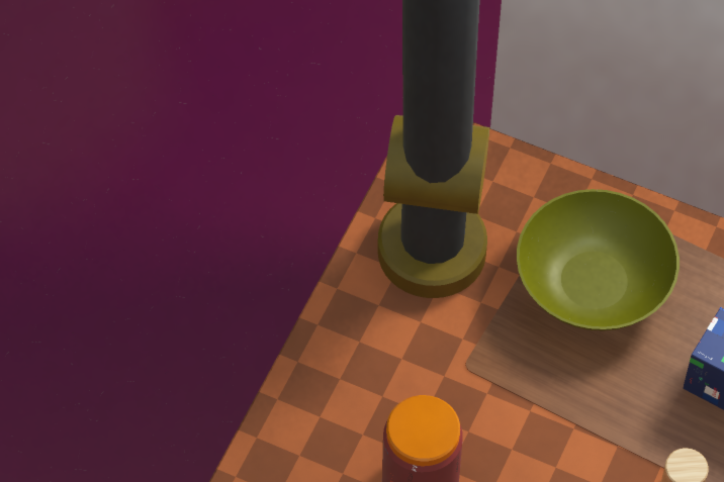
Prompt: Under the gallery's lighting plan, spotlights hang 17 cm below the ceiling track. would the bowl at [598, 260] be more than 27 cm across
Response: No.

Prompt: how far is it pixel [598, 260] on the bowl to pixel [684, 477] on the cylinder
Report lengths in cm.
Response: Straight line: 29 cm.

